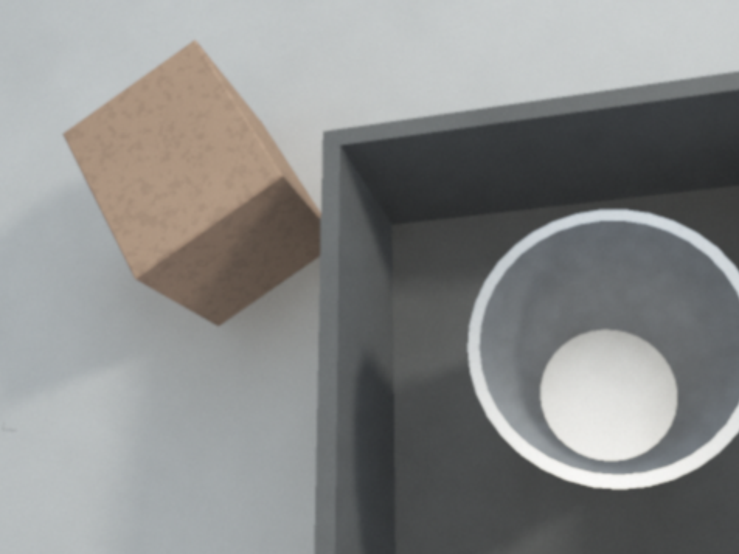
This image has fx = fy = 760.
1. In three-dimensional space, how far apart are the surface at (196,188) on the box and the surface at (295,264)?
Roughly 59 millimetres.
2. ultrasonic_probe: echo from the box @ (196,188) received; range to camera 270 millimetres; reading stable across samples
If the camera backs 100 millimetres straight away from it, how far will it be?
It works out to 370 millimetres.
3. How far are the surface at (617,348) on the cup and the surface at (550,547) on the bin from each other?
It comes to 73 millimetres.
